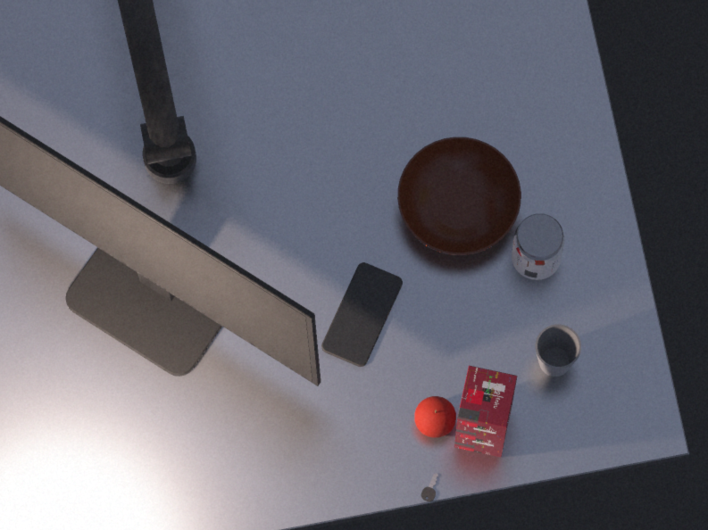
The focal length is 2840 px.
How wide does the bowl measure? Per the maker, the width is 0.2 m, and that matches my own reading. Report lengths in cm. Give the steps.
Actual size: about 20.0 cm, as given
Answer: 20.0 cm
